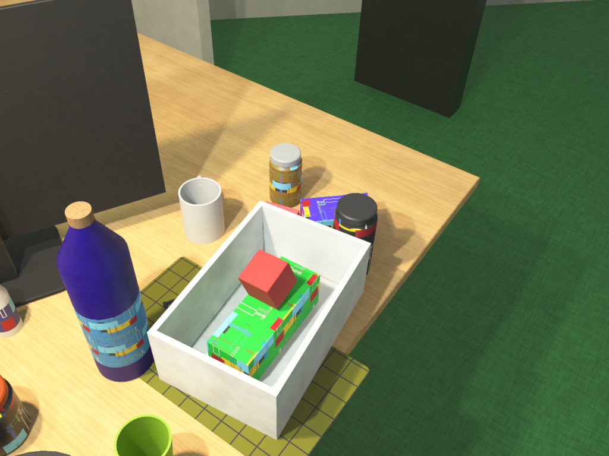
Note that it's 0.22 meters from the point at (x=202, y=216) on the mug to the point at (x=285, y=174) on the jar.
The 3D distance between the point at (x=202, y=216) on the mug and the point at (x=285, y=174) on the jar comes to 0.22 meters.
